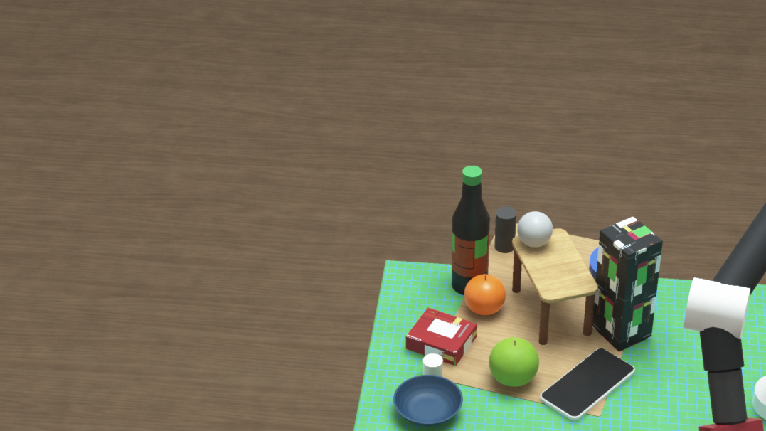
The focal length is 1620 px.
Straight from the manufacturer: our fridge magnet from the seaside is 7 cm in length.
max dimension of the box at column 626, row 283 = 22 cm
